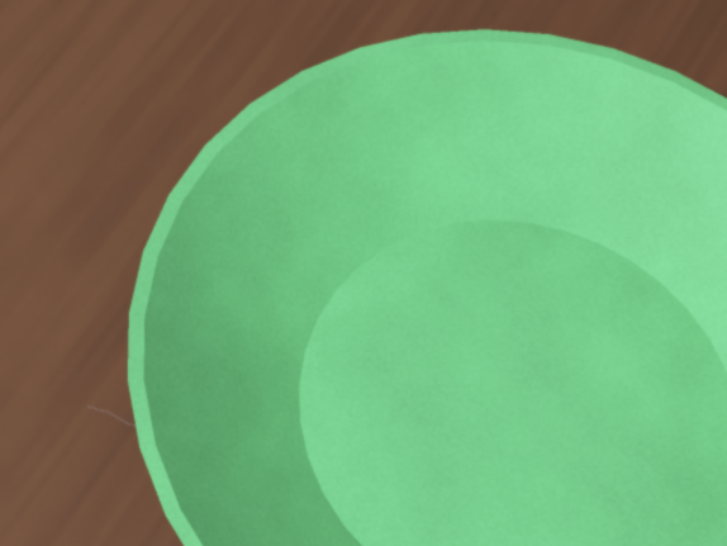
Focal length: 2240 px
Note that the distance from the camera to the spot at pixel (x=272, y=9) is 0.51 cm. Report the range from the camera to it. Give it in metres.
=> Roughly 0.51 metres. The 0.51 cm figure must have the wrong number or unit.
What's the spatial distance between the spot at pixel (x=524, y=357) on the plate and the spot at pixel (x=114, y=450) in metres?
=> roughly 0.087 metres
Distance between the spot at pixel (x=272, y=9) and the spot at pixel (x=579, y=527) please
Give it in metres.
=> I get 0.141 metres.
